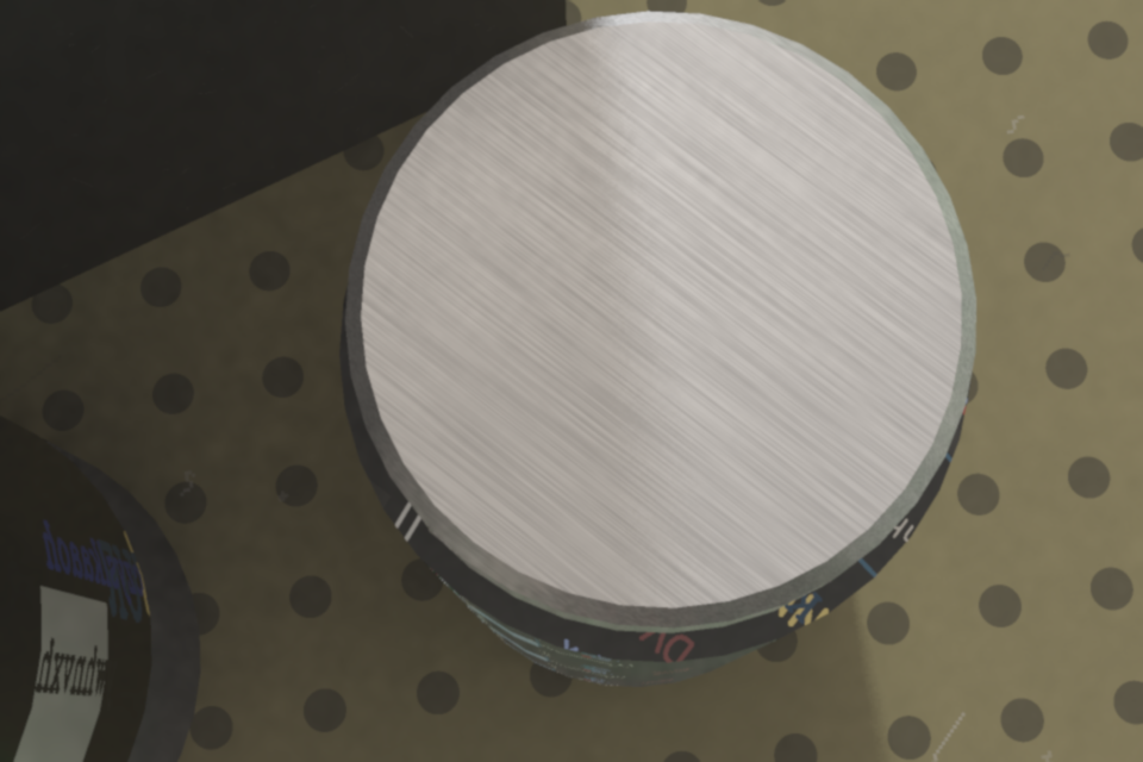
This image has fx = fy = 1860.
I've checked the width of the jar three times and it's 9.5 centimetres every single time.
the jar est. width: 9.5 centimetres
